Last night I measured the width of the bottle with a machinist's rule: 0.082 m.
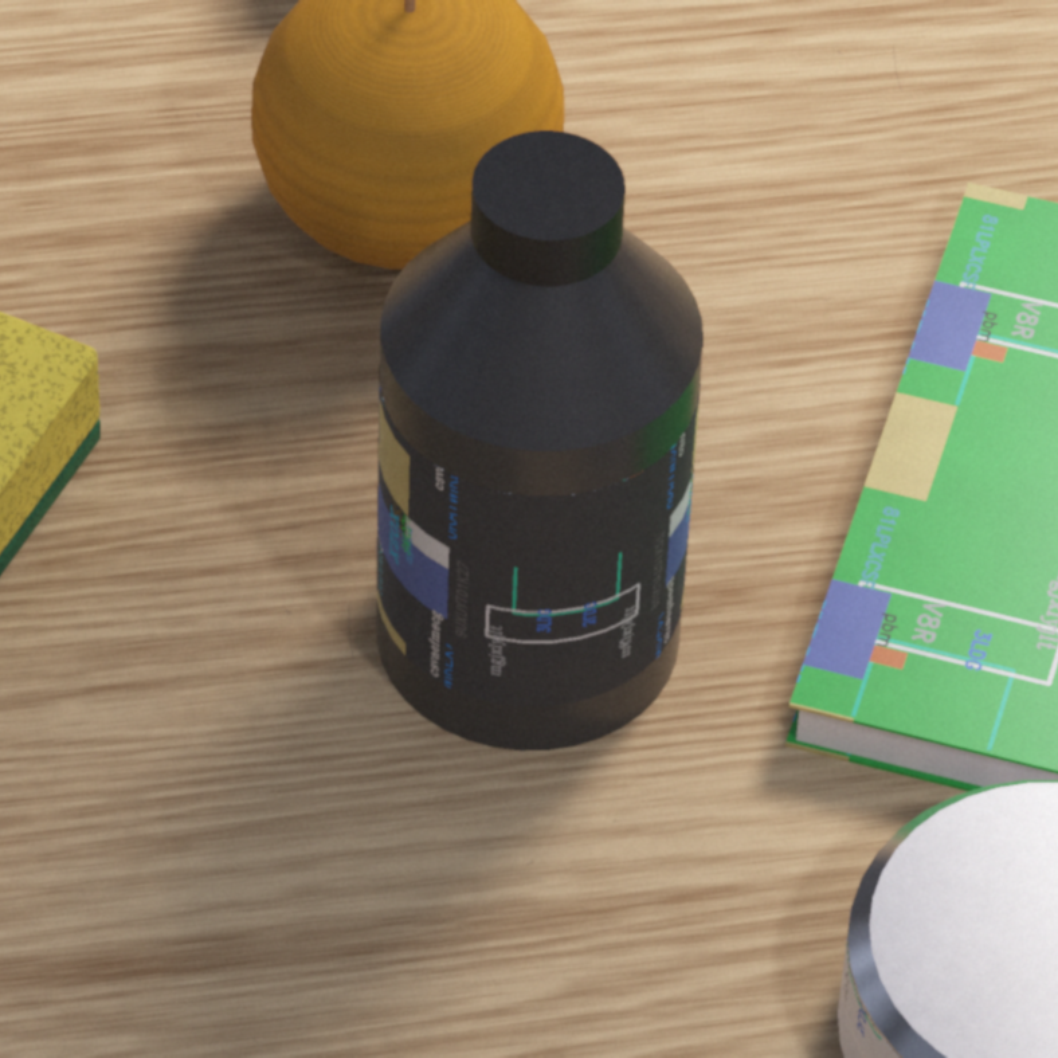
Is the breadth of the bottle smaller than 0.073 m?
No.
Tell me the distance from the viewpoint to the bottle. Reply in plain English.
1.38 m.
